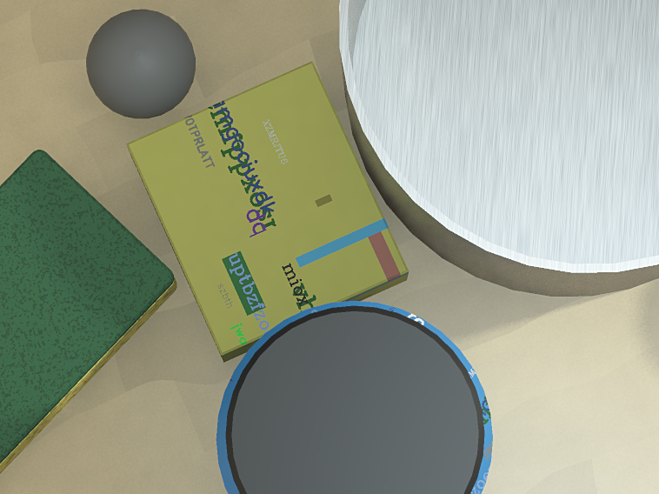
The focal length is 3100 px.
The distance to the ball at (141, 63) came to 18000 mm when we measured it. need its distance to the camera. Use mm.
That 18000 mm doesn't fit this picture. I'd estimate 1107 mm.
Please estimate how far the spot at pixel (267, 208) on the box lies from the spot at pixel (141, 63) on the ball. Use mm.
approx. 68 mm
